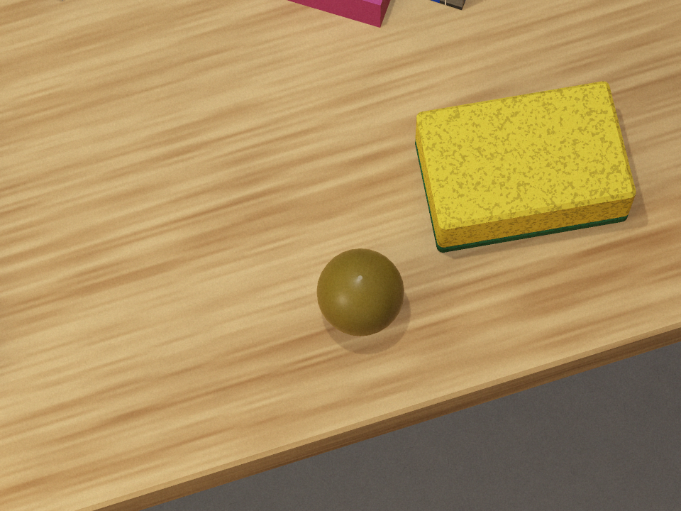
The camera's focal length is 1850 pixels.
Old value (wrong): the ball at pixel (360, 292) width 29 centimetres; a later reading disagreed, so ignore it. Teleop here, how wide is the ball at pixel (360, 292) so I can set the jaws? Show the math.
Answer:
Depth ≈ 83.4 cm
Edge pixels: (329, 322), (390, 261)
Size in pixels = √((390 - 329)² + (322 - 261)²) = 86 px
Actual size = depth · size in pixels / focal length = 83.4 · 86 / 1850 = 3.9 cm
